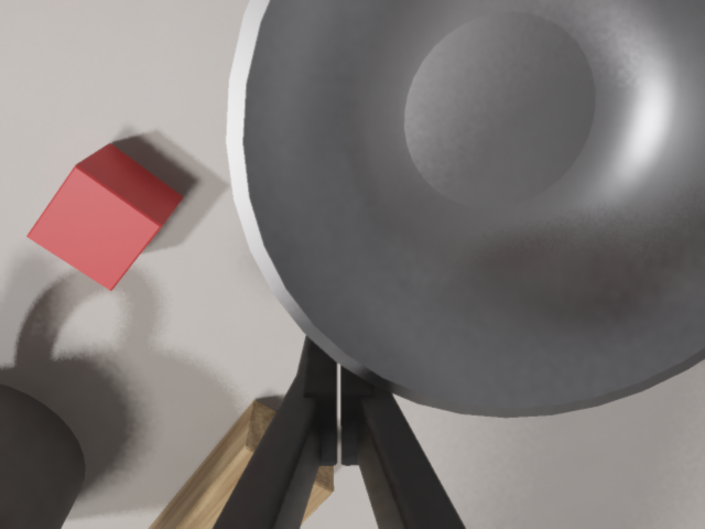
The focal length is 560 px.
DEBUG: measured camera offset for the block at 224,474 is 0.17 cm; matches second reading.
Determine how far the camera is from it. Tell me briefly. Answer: It looks closer to 0.173 metres, so I'd double-check that 0.17 cm.
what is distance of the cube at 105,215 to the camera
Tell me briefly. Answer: The camera is 0.135 metres from the cube at 105,215.
